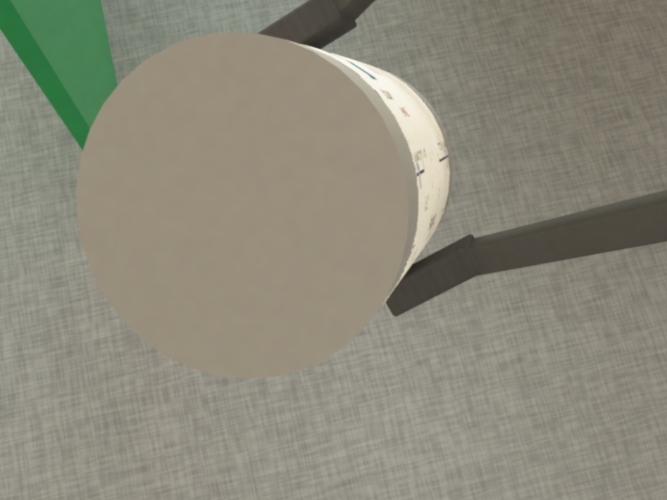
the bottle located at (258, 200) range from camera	15 centimeters.
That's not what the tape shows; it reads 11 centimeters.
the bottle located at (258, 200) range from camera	11 centimeters.
